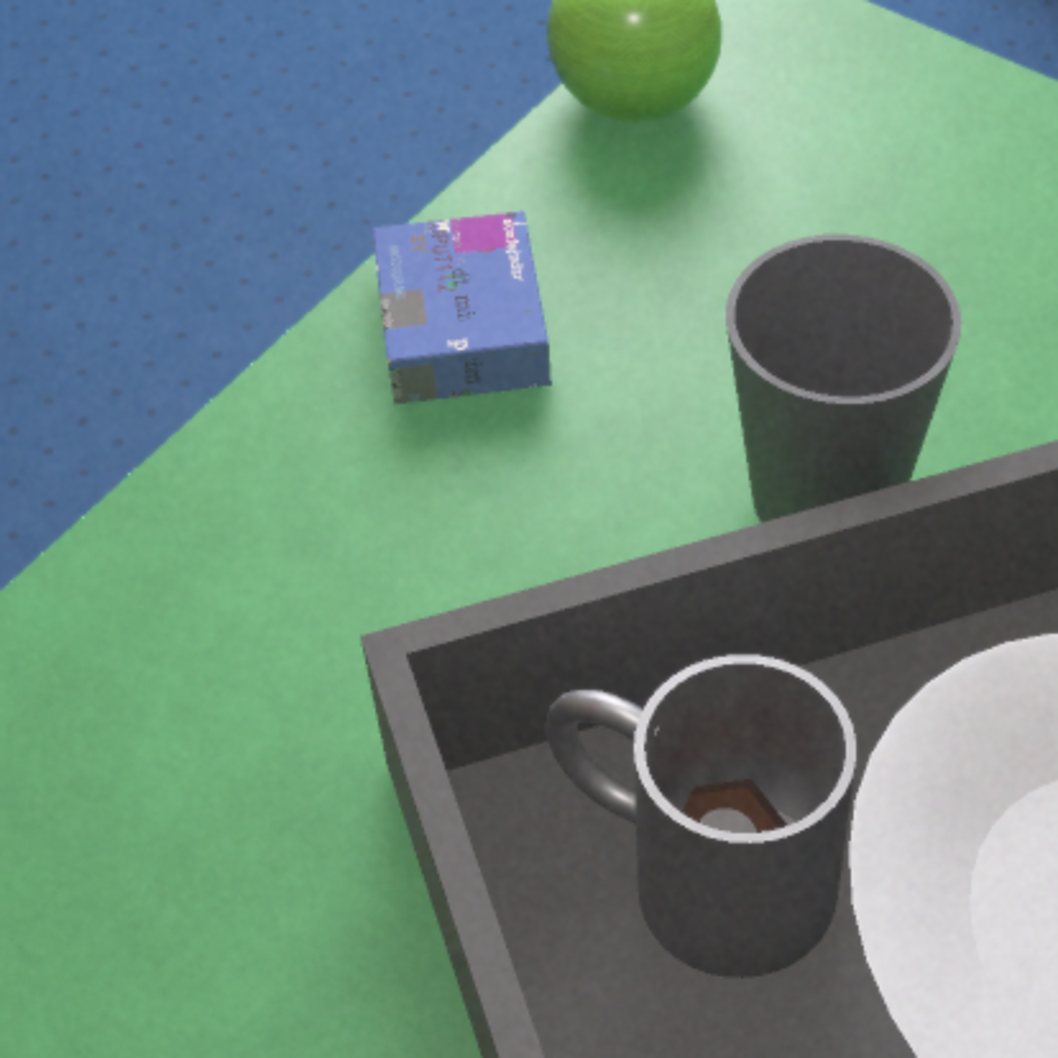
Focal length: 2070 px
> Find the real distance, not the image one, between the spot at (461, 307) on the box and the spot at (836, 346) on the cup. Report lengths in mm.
approximately 150 mm
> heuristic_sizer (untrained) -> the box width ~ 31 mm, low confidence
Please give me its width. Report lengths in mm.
approximately 59 mm
